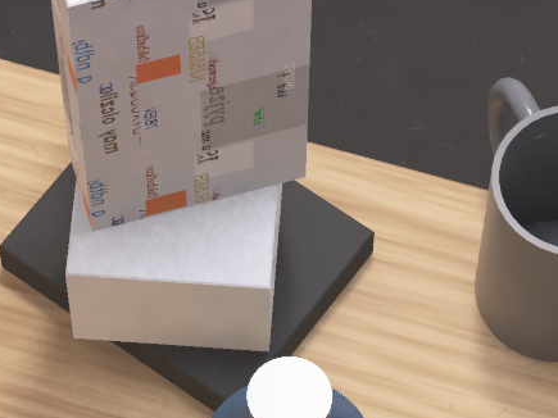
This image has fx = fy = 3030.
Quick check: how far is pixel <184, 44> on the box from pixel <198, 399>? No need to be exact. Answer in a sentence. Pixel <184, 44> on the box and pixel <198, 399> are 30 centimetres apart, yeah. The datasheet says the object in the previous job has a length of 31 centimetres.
Going straight from pixel <184, 44> on the box to pixel <198, 399> covers 30 centimetres.
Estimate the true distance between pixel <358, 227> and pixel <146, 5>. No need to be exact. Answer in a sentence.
Measured in 3D, the distance from pixel <358, 227> to pixel <146, 5> is 33 centimetres.
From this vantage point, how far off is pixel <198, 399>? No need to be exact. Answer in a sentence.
Measured from the camera, pixel <198, 399> is 172 centimetres away.
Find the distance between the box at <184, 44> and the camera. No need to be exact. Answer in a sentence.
The camera depth at the box at <184, 44> is 149 centimetres.
